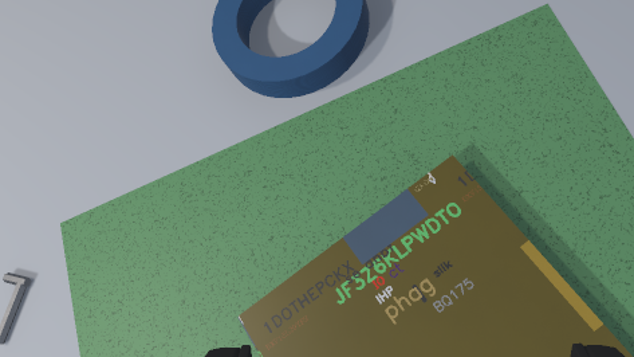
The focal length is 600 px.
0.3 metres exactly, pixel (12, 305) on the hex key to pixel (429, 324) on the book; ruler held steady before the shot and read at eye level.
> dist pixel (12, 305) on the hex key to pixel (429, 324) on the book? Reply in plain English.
From pixel (12, 305) on the hex key to pixel (429, 324) on the book it is 0.3 metres.
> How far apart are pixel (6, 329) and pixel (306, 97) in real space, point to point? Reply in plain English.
Pixel (6, 329) and pixel (306, 97) are 0.271 metres apart.
